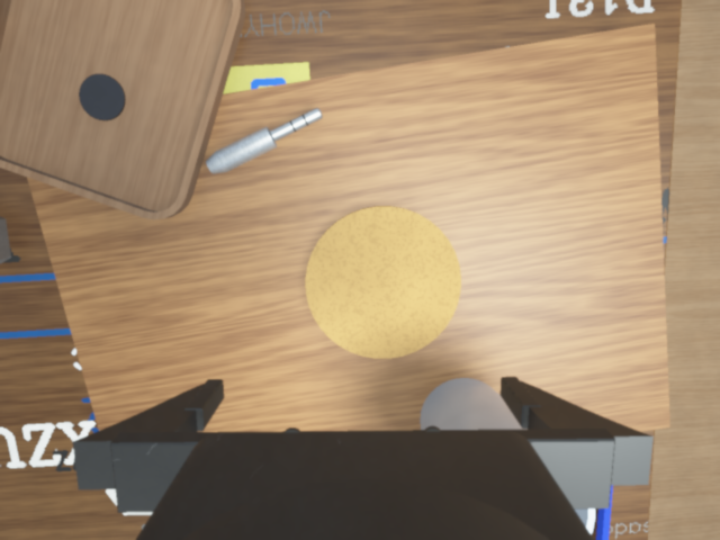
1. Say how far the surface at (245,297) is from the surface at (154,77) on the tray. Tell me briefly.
Straight line: 13 centimetres.
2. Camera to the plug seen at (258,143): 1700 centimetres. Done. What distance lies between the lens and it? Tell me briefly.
That 1700 centimetres doesn't fit this picture. I'd estimate 25.5 centimetres.
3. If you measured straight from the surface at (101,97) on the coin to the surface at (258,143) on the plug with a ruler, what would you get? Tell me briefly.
It's about 8.8 centimetres.
